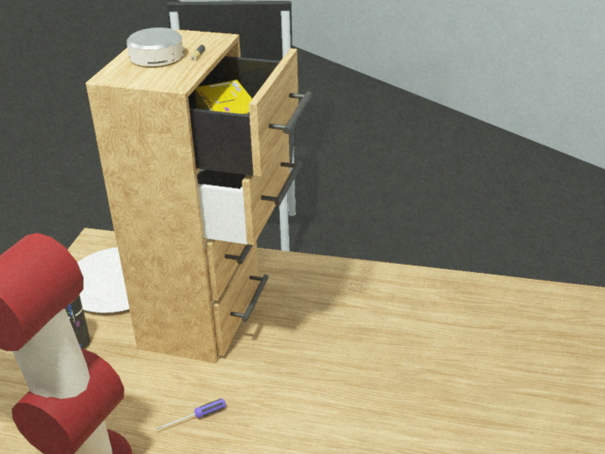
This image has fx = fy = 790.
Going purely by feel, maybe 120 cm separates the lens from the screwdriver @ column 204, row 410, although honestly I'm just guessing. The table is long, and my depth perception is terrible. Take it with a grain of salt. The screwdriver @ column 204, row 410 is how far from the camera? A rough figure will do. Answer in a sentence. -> The camera is 131 cm from the screwdriver @ column 204, row 410.
